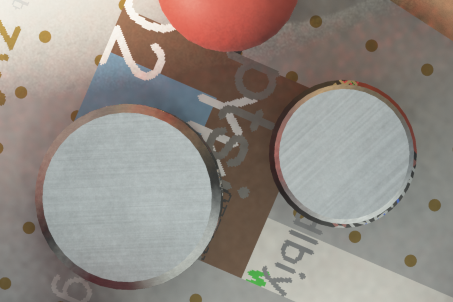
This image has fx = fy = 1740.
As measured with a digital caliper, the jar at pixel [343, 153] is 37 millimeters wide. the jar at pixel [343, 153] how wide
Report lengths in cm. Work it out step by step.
Real size = 3.7 cm, as given
There's nothing to calculate: the width is 3.7 cm.
